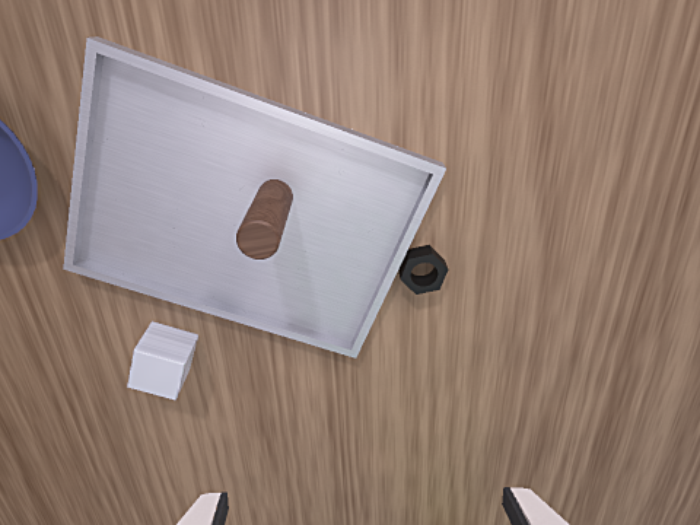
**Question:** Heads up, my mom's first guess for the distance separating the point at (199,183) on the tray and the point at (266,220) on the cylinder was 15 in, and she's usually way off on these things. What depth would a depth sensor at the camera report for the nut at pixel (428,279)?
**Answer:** ~12.1 in

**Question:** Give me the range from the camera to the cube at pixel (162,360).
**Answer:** ~12 in

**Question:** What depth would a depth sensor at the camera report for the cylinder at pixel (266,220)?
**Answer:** ~8.9 in

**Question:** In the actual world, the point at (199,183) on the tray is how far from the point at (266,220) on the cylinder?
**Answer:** ~3.1 in

